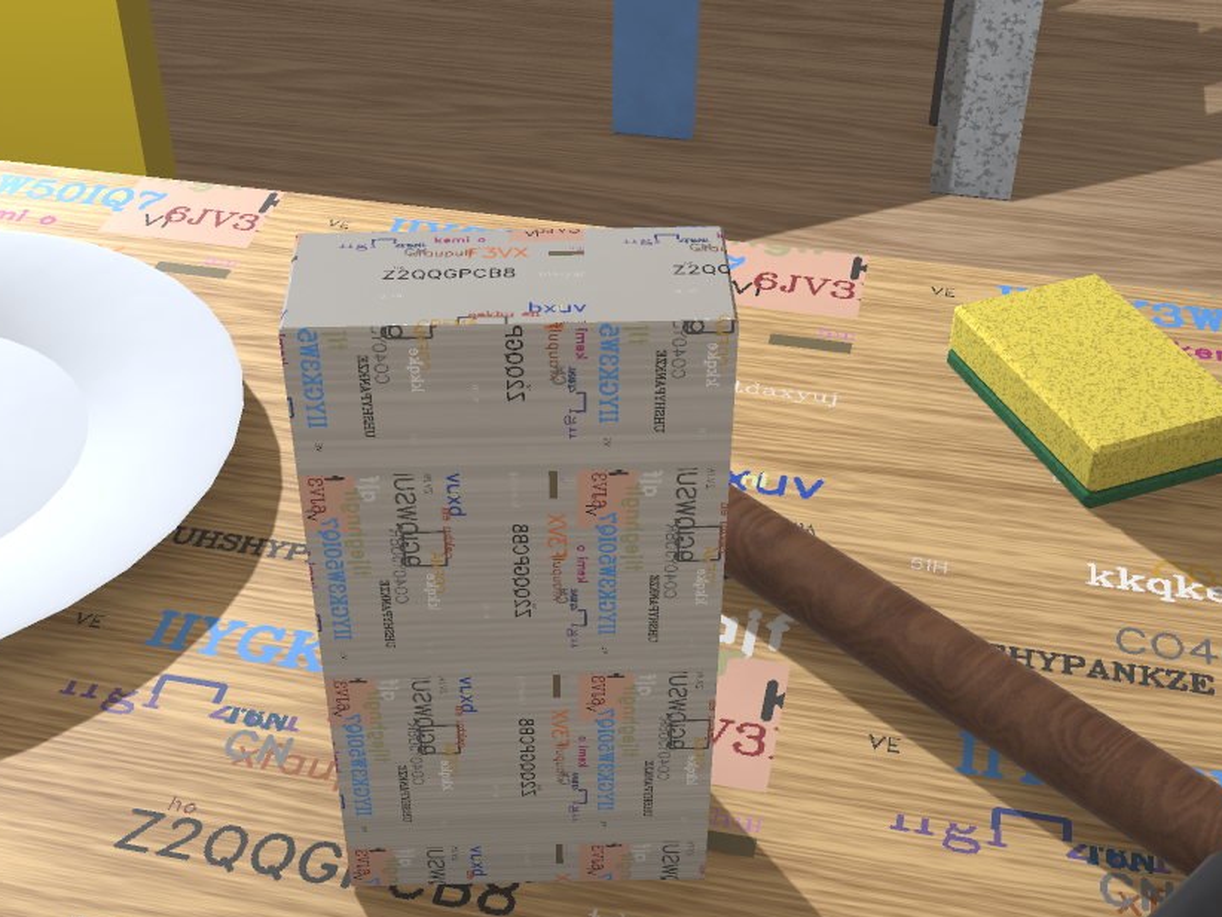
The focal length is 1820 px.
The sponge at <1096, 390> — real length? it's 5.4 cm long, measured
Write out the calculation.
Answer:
Actual size = 5.4 cm, as given
Answer: 5.4 cm
